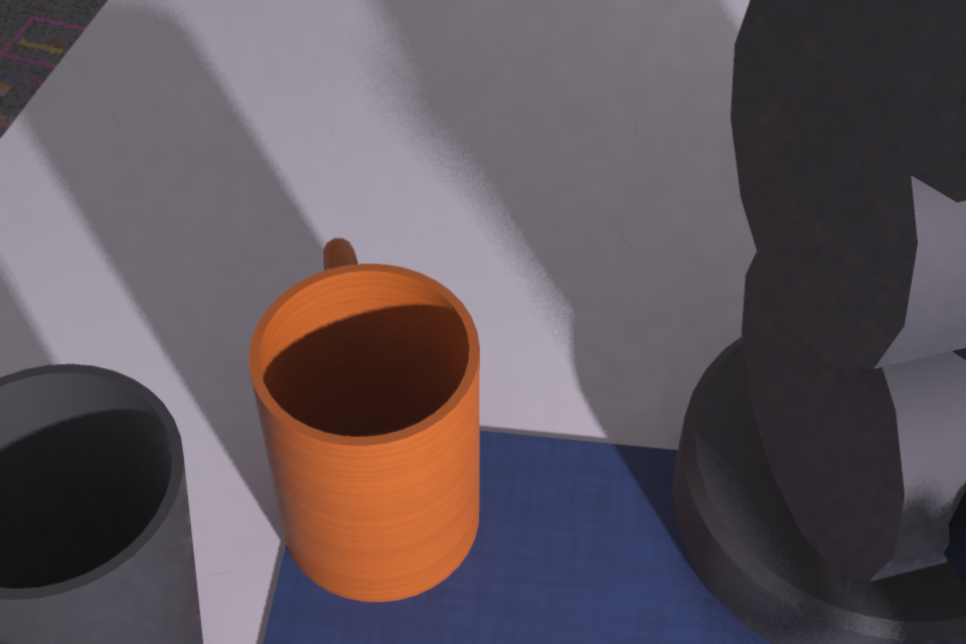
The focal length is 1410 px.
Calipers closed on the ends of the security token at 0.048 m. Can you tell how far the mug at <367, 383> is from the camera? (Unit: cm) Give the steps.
Real size ≈ 11.1 cm
Opposite edges: (364, 264), (364, 601)
Size in the image = 601 − 264 = 337 px
Depth = focal length × real size / size in the image = 1410 × 11.1 / 337 = 46.4 cm
